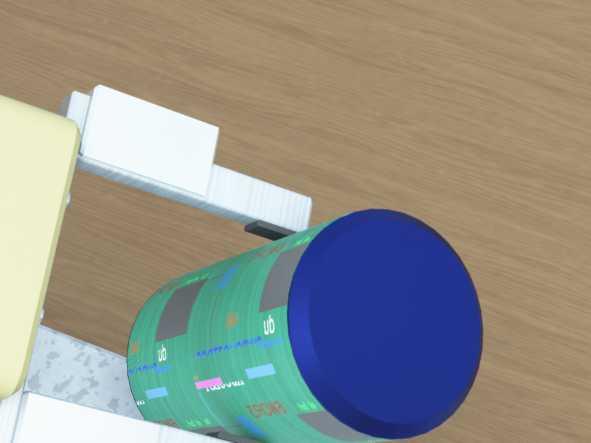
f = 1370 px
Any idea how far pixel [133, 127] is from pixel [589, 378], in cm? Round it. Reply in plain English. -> Estimated: 101 centimeters.
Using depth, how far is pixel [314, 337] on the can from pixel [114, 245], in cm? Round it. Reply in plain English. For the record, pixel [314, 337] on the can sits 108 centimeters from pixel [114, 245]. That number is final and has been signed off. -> It's 108 centimeters, as stated.
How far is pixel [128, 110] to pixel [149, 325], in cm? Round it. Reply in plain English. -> Straight line: 8 centimeters.
